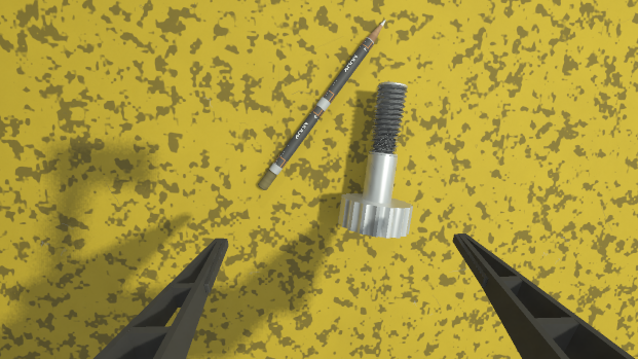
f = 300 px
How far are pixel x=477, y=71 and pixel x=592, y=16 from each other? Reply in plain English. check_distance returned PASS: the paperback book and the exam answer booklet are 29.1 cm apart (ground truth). The vector from pixel x=477, y=71 to pixel x=592, y=16 has a length of 9.7 cm.
